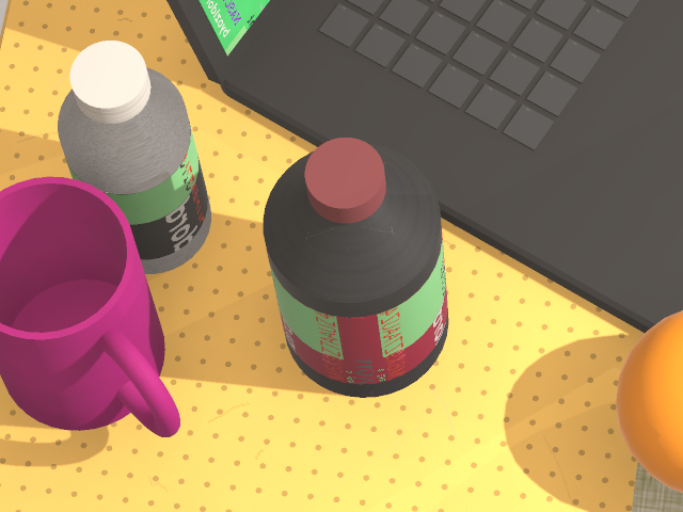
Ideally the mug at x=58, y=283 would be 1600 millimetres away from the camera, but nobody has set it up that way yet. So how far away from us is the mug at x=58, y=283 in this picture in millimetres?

1208 millimetres

